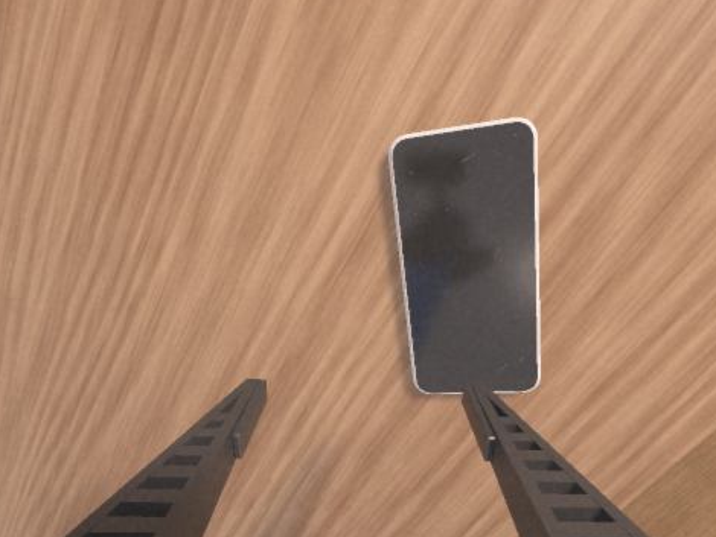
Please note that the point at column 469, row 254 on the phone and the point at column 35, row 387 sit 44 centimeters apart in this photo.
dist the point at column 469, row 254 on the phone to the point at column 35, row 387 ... 44 centimeters
